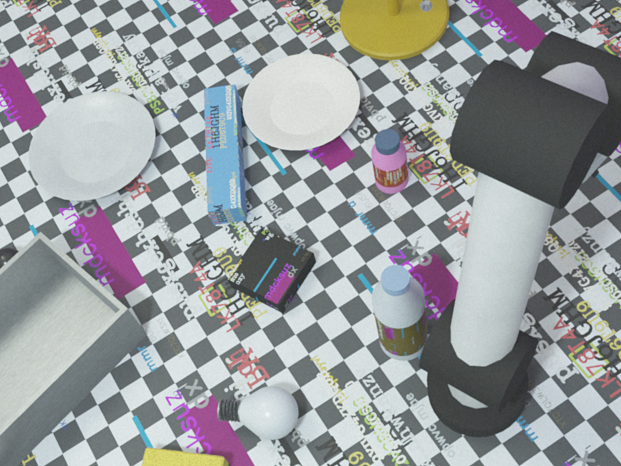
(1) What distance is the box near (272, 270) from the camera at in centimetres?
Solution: 113.6 cm
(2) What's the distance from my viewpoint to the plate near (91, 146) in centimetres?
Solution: 129.4 cm
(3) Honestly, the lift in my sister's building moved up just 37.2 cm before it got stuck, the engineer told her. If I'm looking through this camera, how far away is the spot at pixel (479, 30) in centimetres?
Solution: 130.1 cm
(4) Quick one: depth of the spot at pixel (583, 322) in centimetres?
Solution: 107.6 cm
